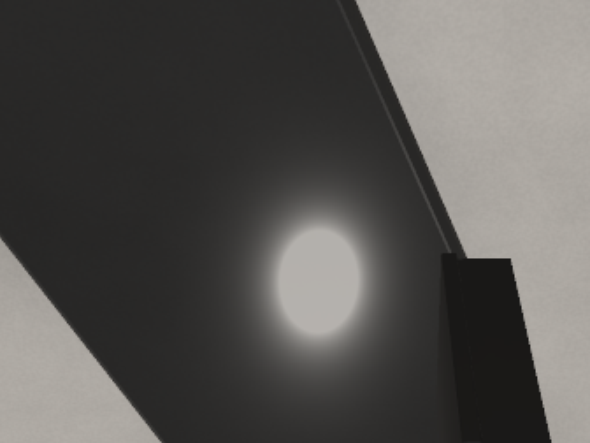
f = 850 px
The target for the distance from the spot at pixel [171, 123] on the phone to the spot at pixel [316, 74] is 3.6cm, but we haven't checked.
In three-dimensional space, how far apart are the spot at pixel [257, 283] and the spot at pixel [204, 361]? About 2.3cm
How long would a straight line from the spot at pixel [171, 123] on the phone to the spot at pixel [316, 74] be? About 2.7cm
